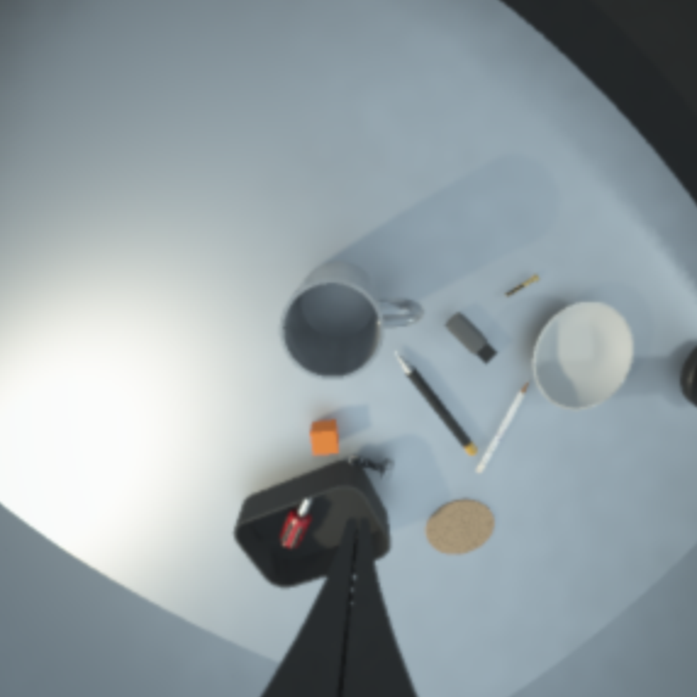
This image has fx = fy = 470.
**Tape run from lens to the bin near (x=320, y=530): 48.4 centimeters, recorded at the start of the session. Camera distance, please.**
48.4 centimeters.

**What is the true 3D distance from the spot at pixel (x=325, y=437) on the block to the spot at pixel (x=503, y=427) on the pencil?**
~17.5 centimeters.

